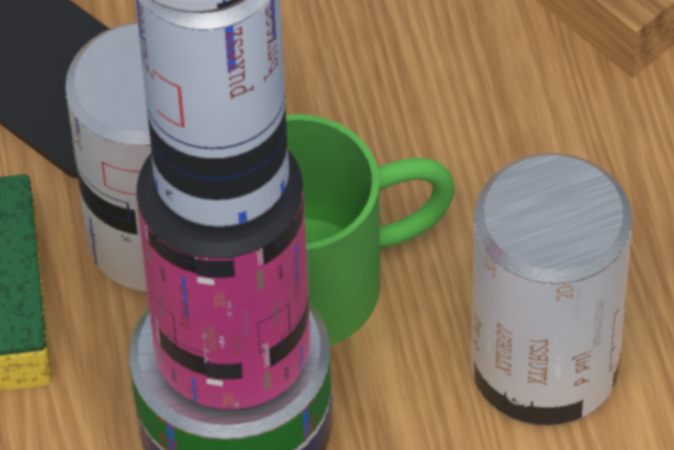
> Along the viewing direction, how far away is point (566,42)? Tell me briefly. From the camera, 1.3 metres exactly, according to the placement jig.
1.3 metres, as you mentioned.
